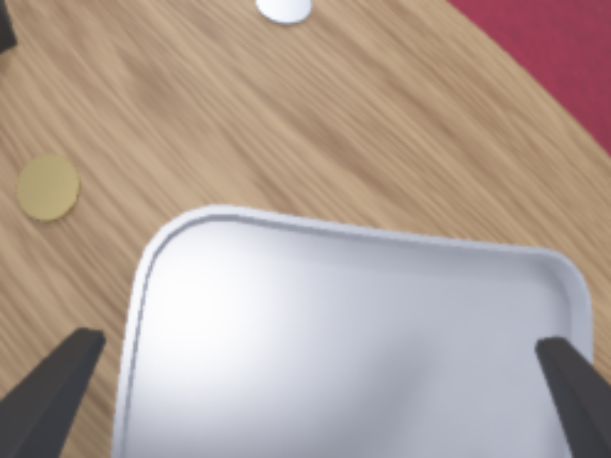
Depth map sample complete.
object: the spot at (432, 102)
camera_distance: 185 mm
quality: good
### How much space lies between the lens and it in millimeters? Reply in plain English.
Along the camera's viewing axis, the spot at (432, 102) is 185 mm out.

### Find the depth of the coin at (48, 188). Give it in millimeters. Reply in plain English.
The camera is separated from the coin at (48, 188) by 139 mm.

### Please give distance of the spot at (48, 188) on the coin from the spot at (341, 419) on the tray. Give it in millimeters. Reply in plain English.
Measured point to point, the spot at (48, 188) on the coin and the spot at (341, 419) on the tray are 129 mm apart.

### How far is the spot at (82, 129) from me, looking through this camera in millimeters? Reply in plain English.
The spot at (82, 129) has a depth from the camera of 149 mm.

